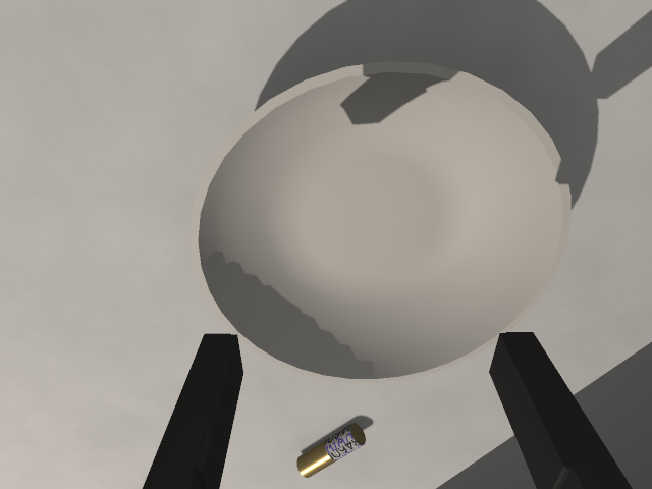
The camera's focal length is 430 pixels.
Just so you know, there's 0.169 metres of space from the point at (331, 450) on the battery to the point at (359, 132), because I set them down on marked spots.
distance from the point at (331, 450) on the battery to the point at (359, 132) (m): 0.169
